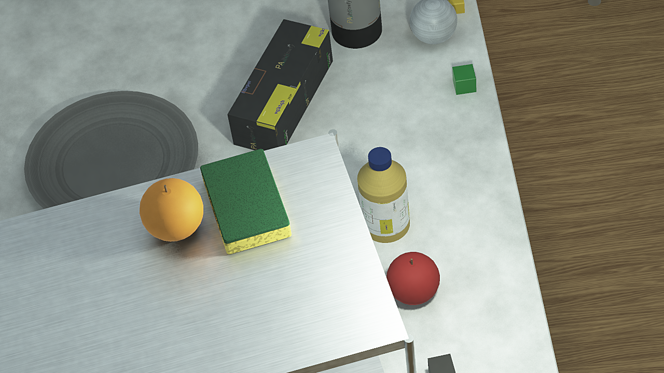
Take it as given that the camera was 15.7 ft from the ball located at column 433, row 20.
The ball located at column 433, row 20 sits 15.7 ft from the camera.
